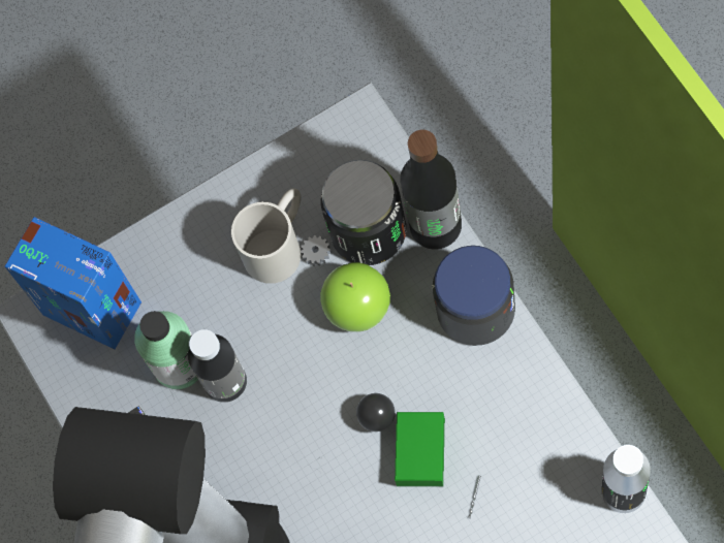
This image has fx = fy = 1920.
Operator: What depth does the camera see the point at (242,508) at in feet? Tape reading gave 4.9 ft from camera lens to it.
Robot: 4.9 ft
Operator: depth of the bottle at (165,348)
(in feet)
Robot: around 5.1 ft
